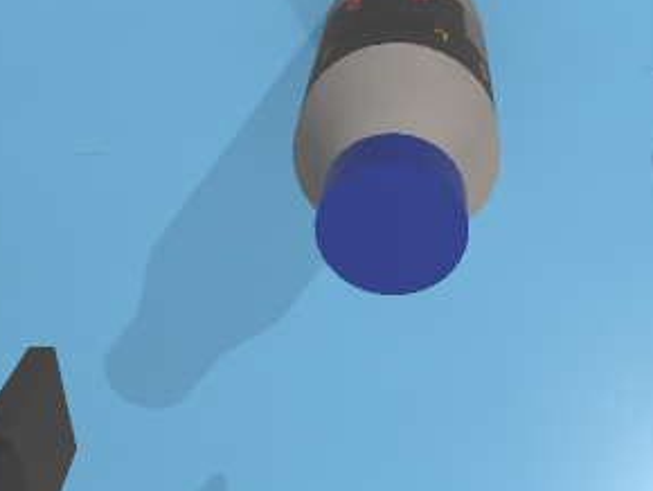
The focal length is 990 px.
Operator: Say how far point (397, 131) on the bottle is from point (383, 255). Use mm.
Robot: About 25 millimeters, straight-line.
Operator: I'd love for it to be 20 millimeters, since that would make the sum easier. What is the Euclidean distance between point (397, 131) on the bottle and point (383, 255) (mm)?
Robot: My estimate is 25 millimeters.
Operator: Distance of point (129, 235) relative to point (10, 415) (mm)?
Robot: The distance is about 189 millimeters.
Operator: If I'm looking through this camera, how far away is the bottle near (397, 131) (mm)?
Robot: The depth is 197 millimeters.
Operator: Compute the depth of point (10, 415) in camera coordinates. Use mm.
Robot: It's 137 millimeters away.
